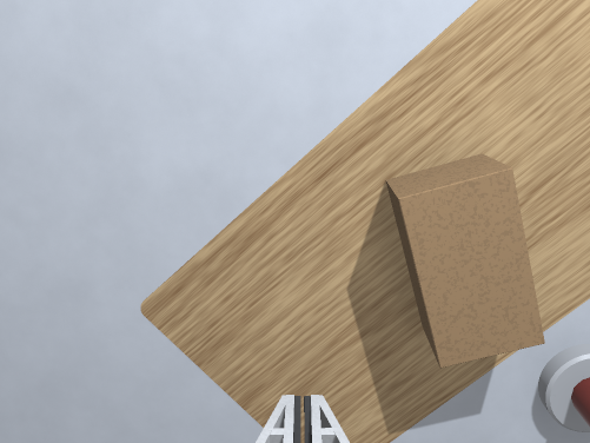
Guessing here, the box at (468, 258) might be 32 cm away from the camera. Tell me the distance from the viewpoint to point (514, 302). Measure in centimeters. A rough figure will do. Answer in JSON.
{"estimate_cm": 41}
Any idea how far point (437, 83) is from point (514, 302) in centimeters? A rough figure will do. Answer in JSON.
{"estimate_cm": 20}
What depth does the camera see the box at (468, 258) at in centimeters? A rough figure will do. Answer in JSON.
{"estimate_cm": 40}
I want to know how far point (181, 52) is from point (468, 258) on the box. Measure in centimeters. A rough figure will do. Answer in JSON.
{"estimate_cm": 30}
